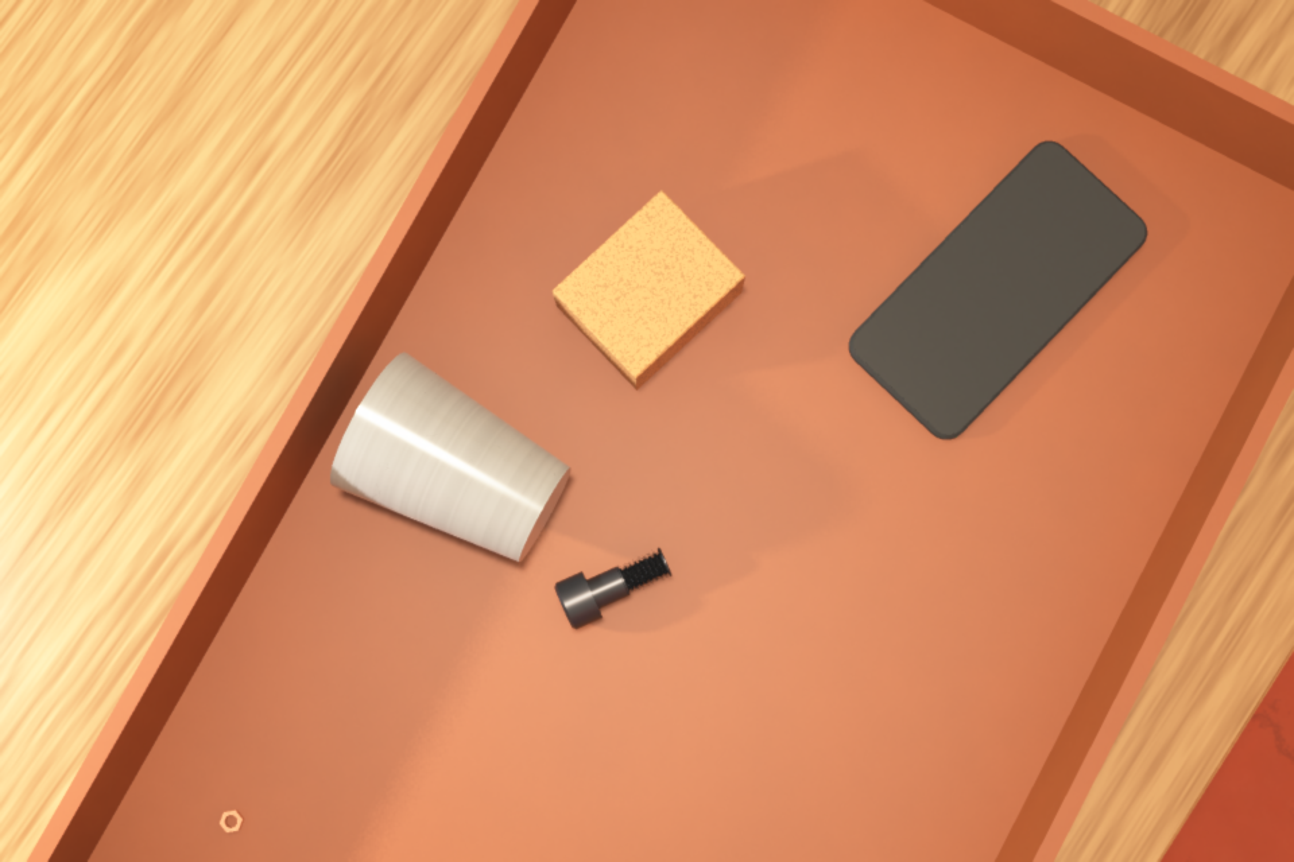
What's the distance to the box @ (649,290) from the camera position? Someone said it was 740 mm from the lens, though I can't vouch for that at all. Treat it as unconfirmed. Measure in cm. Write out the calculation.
Actual span ~ 7.4 cm
Edge pixels: (592, 342), (705, 236)
Apparent span = sqrt((705 - 592)**2 + (342 - 236)**2) = 155 px
Focal length ~ 1840 px
Distance = focal length * actual span / apparent span = 1840 * 7.4 / 155 = 87.8 cm
